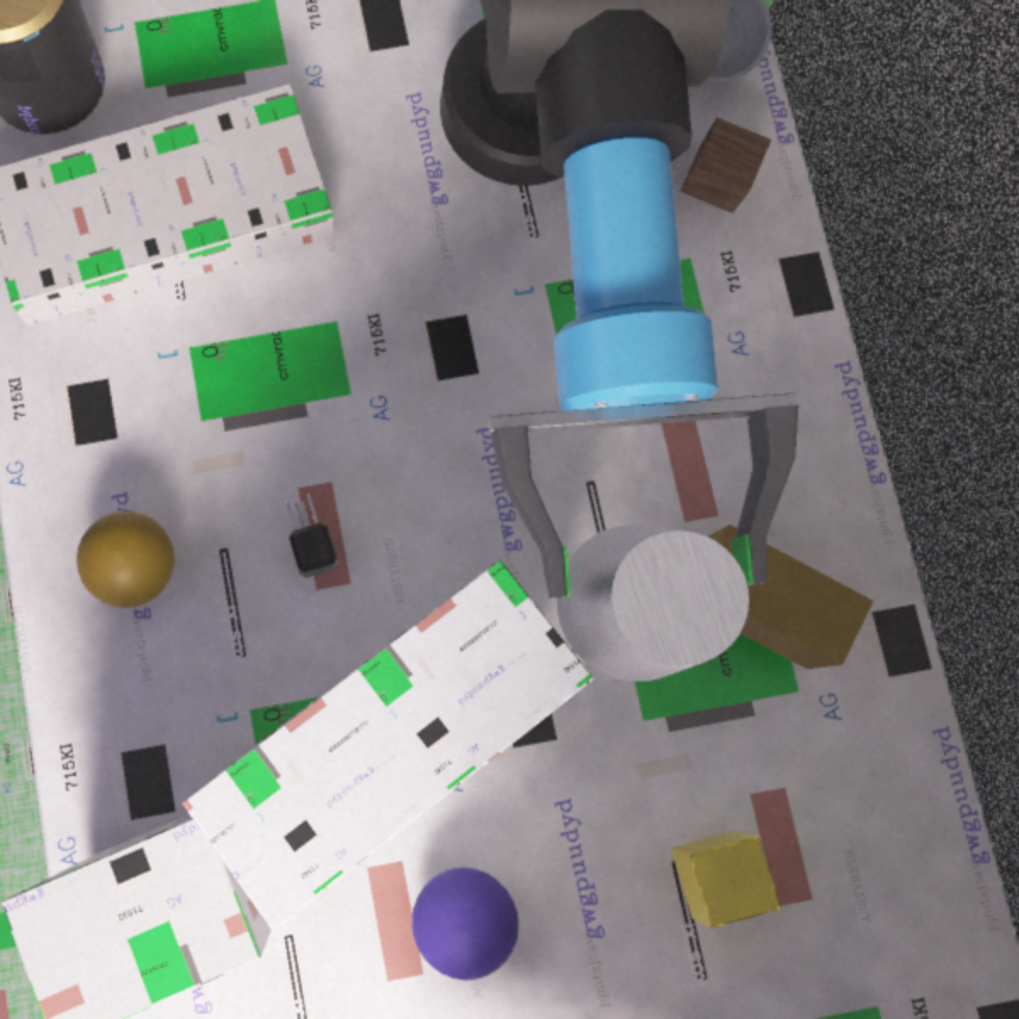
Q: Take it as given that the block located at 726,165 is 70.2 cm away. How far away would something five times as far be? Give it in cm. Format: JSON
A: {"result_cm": 351}
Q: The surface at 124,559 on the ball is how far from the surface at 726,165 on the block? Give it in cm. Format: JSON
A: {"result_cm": 41.7}
